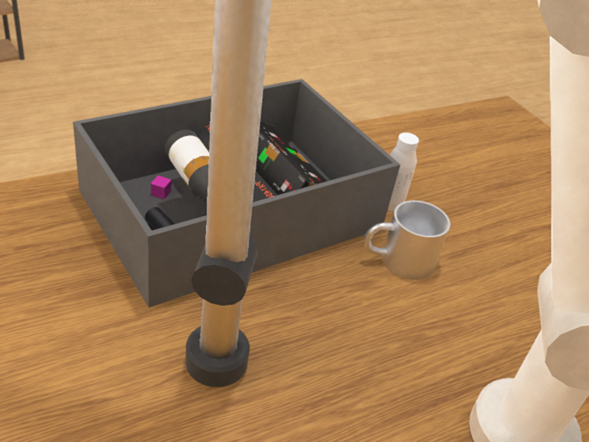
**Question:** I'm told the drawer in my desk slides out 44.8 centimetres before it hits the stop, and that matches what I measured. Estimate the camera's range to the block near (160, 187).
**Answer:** 100 centimetres or so.

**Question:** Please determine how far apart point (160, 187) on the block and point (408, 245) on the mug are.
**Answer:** My estimate is 37.2 centimetres.

